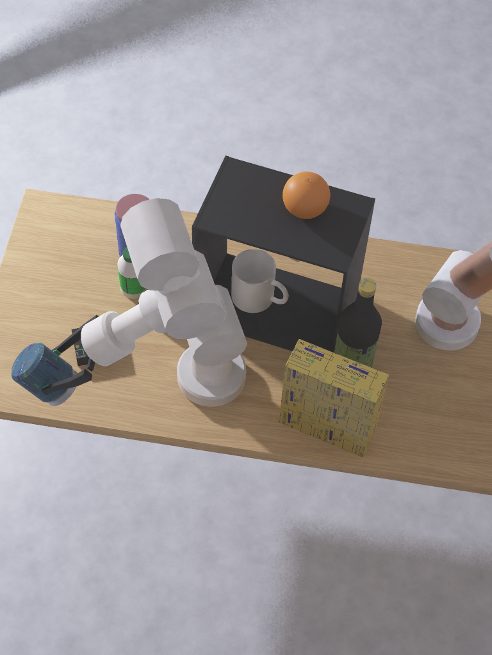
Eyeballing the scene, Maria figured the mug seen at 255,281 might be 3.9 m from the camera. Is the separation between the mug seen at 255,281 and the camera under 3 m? Yes.
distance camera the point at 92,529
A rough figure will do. 2.9 m.
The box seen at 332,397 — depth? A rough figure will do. 2.1 m.
